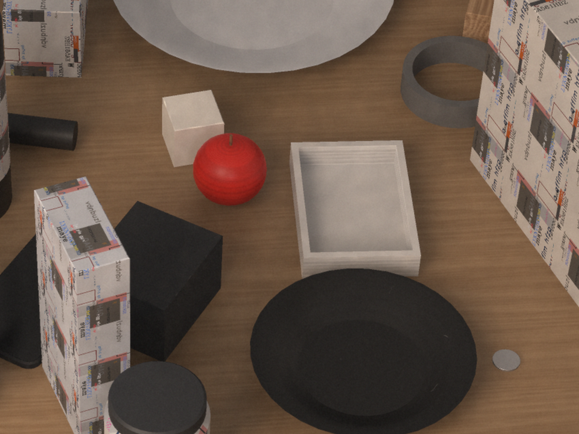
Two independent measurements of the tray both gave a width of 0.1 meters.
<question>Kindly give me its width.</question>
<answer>0.1 meters</answer>
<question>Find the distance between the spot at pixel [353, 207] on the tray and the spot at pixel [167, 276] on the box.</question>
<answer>around 0.2 meters</answer>
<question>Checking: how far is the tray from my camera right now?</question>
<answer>around 1.9 meters</answer>
